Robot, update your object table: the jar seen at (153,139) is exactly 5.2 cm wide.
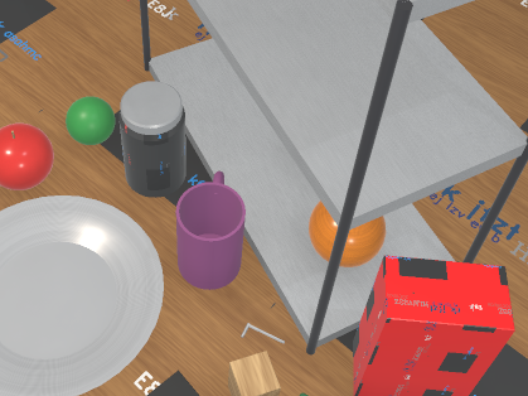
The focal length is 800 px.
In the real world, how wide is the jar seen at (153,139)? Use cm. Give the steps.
True size ≈ 5.2 cm (given)
So the width is 5.2 cm.
